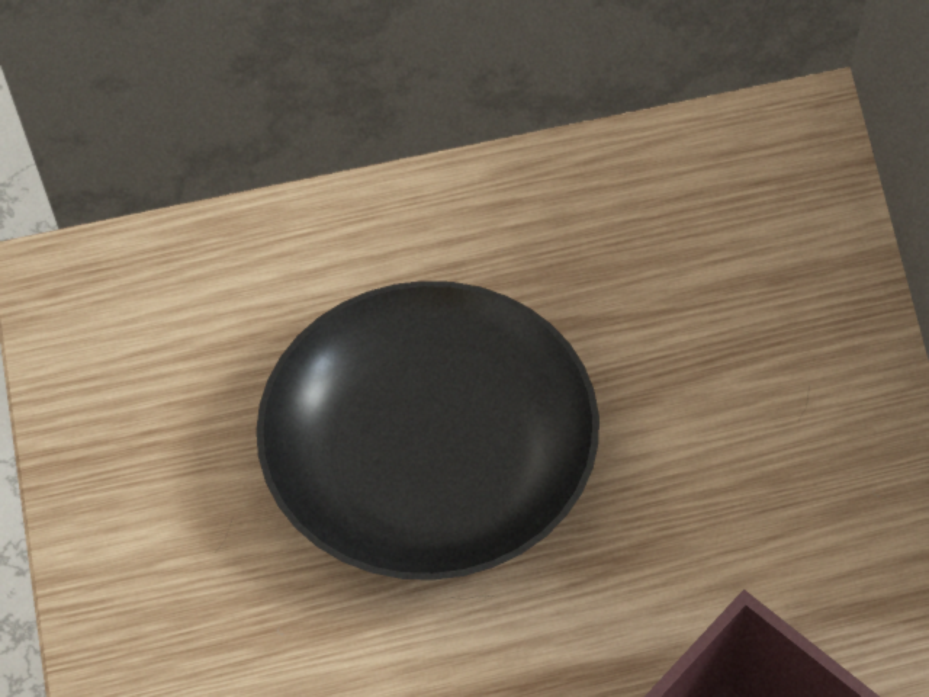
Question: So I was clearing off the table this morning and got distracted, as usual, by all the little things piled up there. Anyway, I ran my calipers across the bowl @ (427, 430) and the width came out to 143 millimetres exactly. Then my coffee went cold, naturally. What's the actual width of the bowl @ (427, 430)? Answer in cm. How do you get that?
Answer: True size = 14.3 cm (as stated)
There's nothing to calculate: the width is 14.3 cm.
